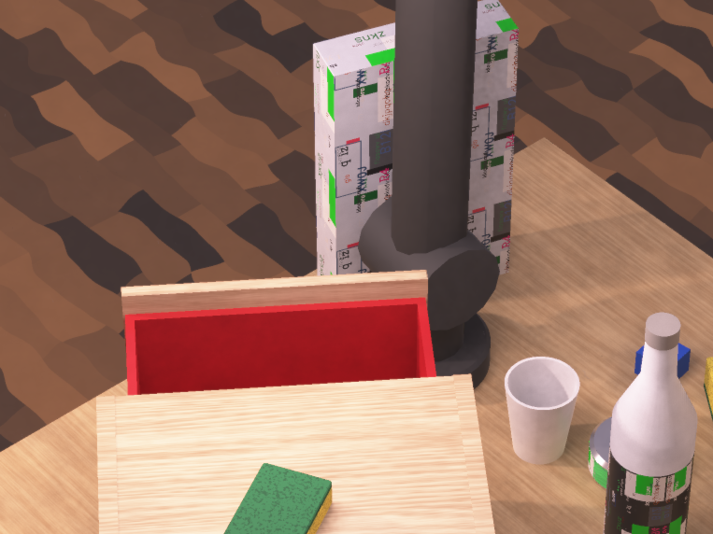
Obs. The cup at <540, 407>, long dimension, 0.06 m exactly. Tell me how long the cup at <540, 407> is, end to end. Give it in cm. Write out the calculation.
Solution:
Actual span = 6.0 cm (as stated)
So the length is 6.0 cm.
